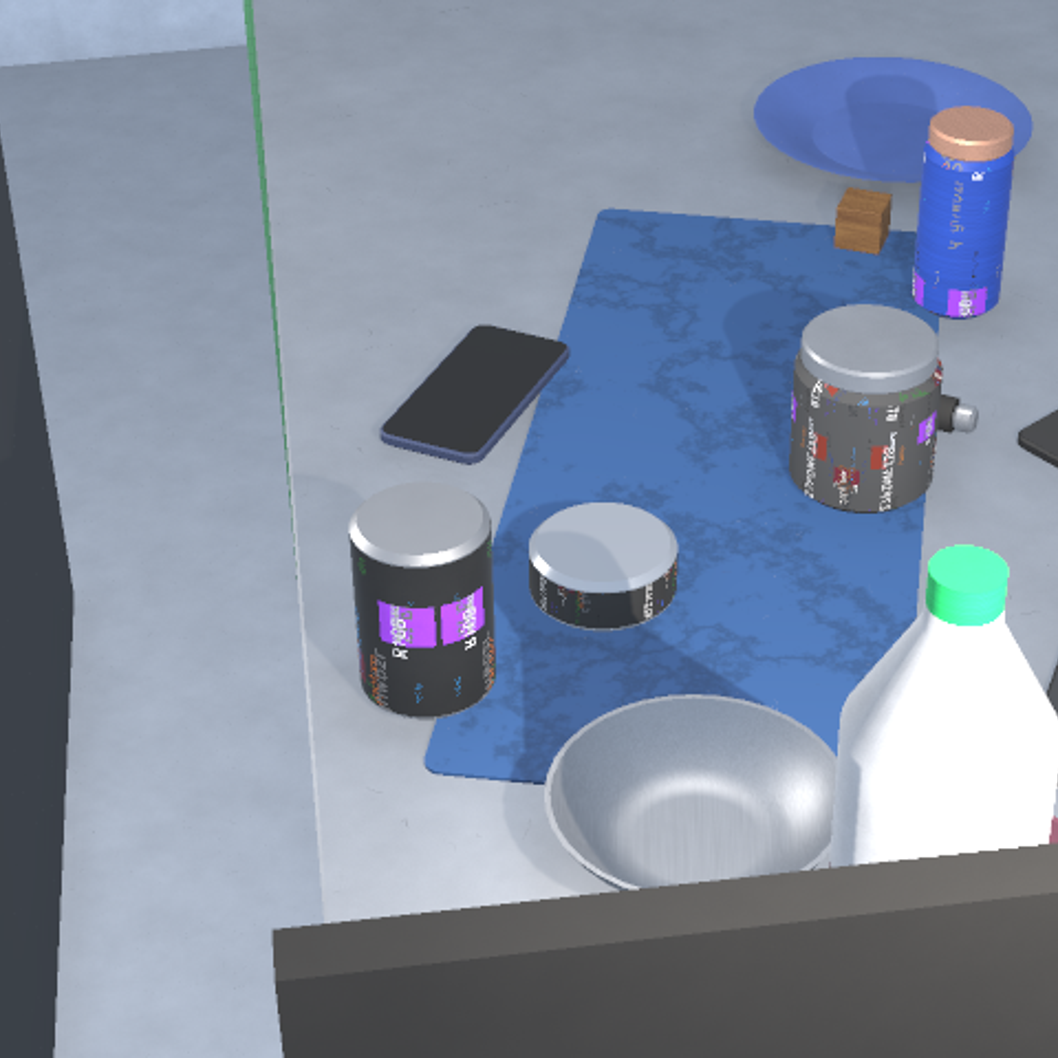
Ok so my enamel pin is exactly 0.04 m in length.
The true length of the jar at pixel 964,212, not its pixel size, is 0.14 m.
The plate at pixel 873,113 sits 1.92 m from the camera.
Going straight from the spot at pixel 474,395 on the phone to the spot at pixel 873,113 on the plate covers 0.51 m.
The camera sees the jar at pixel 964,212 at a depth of 1.61 m.
